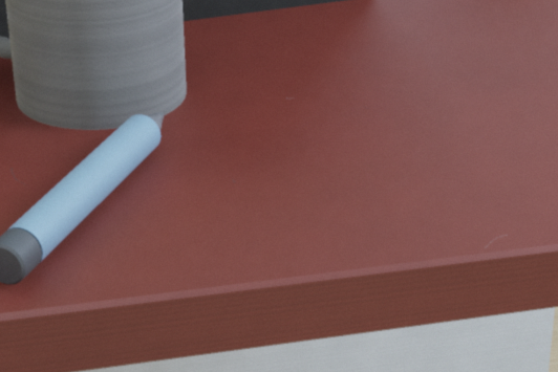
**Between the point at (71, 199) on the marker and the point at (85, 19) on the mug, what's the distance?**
10.5 centimeters

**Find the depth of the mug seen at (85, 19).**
63.3 centimeters

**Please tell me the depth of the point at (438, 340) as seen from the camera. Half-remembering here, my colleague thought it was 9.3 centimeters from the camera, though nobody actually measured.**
172.9 centimeters

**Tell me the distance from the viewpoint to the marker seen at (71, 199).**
56.5 centimeters

